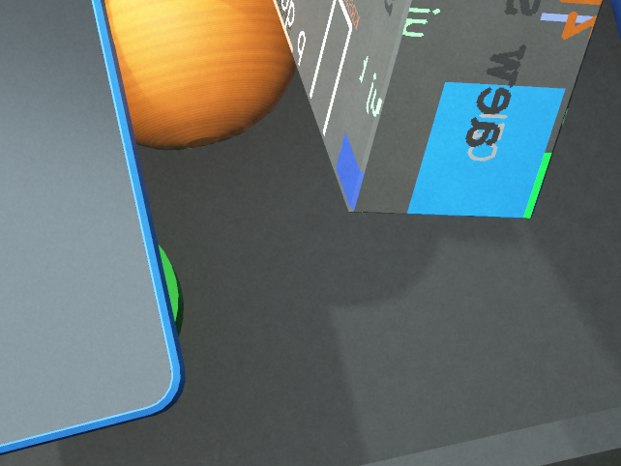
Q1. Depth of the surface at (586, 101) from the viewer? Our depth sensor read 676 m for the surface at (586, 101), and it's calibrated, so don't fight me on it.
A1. That 676 m doesn't fit this picture. I'd estimate 676 mm.

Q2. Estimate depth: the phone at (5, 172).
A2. 612 mm

